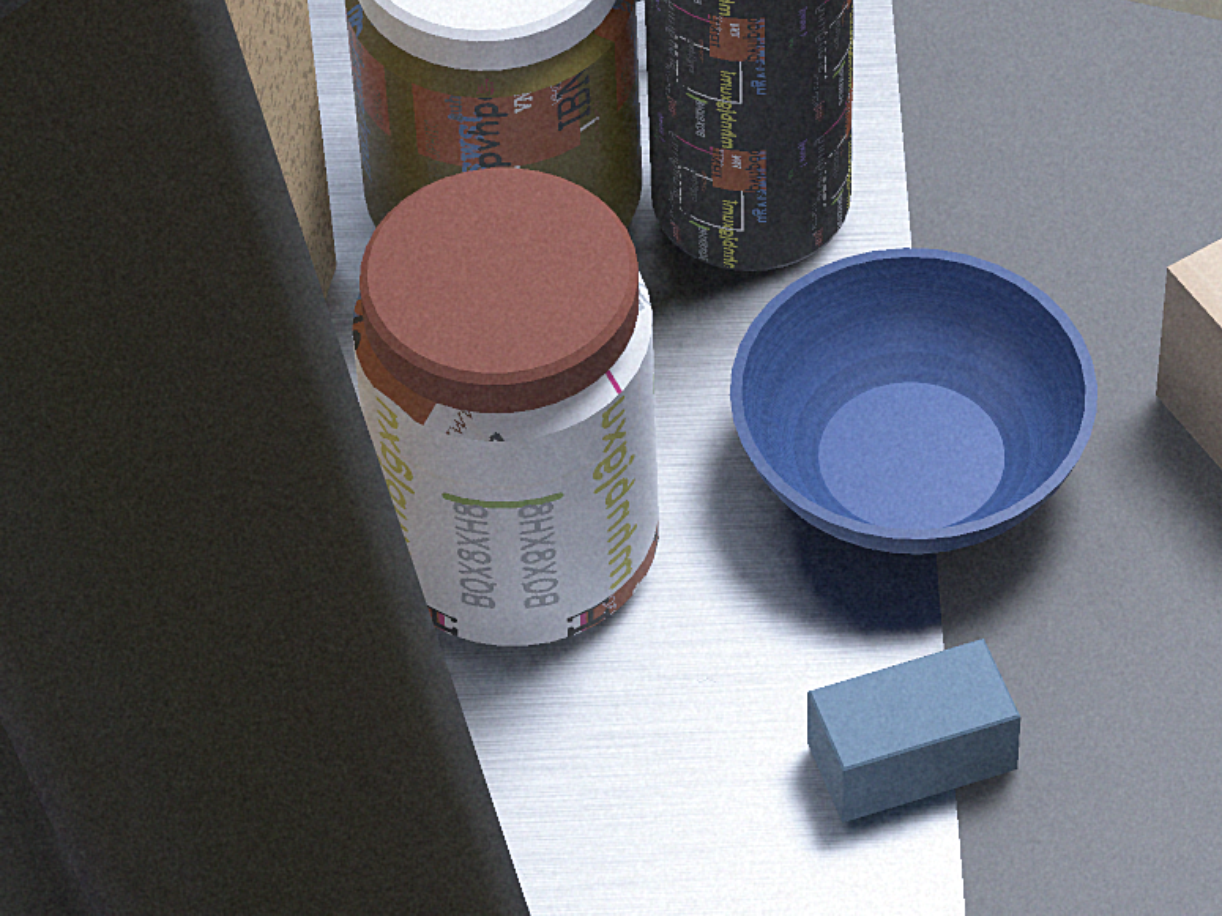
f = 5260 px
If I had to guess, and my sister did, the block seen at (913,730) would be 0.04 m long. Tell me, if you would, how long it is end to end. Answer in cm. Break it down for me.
Depth ≈ 127.5 cm
Endpoints: (816, 759), (1010, 700)
Size in the image = sqrt((1010 - 816)^2 + (759 - 700)^2) = 203 px
Actual size = depth * size in the image / focal length = 127.5 * 203 / 5260 = 4.9 cm
